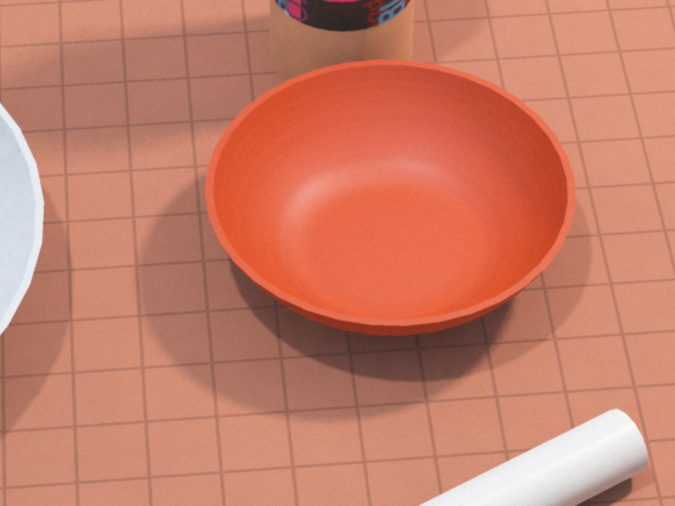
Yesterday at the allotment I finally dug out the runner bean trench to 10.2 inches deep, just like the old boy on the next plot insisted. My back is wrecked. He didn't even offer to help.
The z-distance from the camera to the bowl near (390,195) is 40.4 inches.
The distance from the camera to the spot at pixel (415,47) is 42.9 inches.
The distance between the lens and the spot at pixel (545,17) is 43.5 inches.
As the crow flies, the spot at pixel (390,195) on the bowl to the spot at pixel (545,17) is 5.1 inches.
